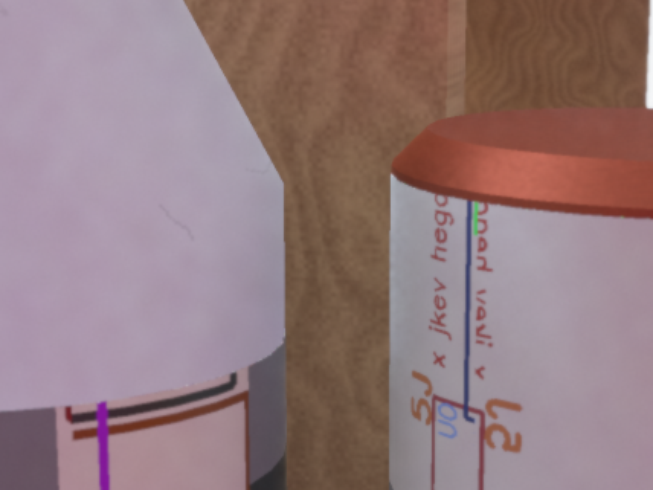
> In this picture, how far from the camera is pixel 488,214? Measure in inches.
~6.4 inches.
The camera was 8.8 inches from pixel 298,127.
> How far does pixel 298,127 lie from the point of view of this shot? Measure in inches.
8.8 inches.
